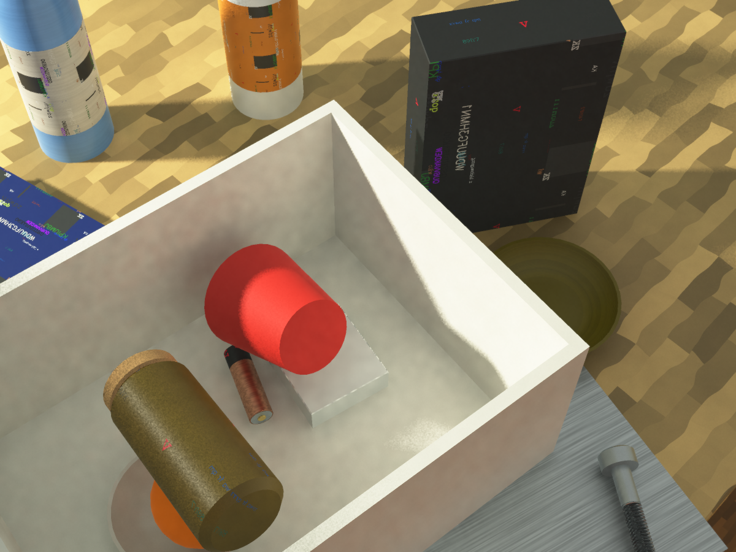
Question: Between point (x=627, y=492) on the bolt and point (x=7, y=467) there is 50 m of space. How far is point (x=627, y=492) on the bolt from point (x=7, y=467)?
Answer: About 50.2 cm, going by the photo. Is 50 m a typo?

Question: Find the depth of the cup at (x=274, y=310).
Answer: 80.7 cm

